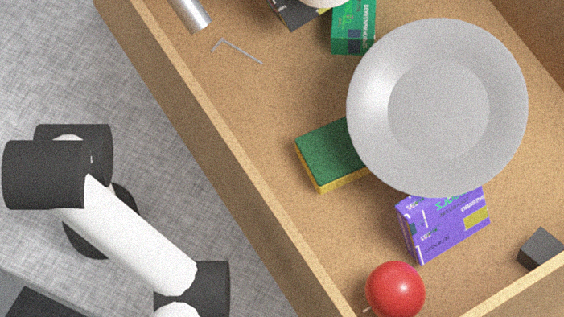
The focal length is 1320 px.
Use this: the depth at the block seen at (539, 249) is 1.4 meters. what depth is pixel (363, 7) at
1.53 meters
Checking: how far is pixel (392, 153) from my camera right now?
1.41 meters
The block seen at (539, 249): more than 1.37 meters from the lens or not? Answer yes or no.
Yes
